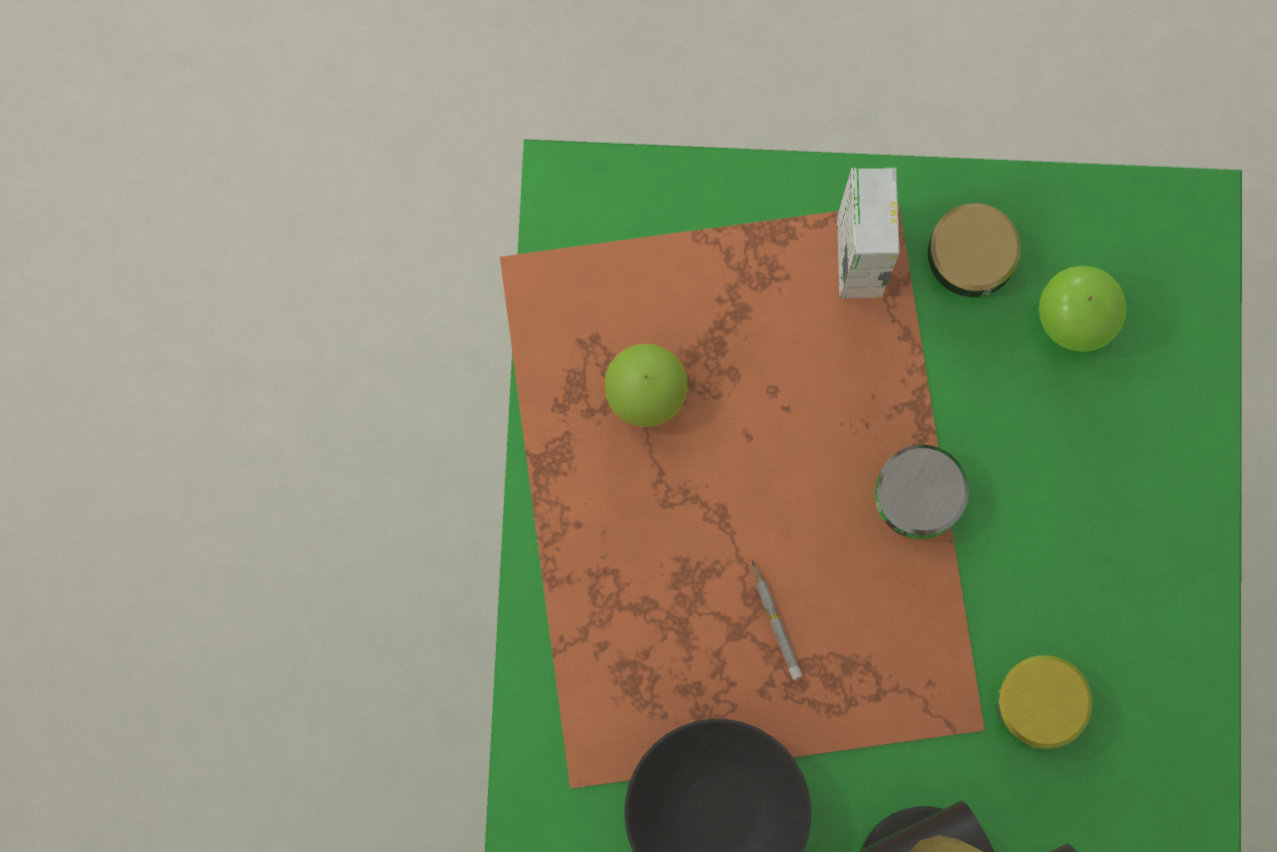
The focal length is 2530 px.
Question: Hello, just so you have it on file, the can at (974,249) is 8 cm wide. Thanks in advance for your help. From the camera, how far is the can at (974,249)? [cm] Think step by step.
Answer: Actual span: about 8.0 cm (from the question)
Edge pixels: (936, 227), (1012, 273)
Span in pixels = sqrt((1012 - 936)^2 + (273 - 227)^2) = 89 px
Depth = focal length * actual span / span in pixels = 2530 * 8.0 / 89 = 227.4 cm
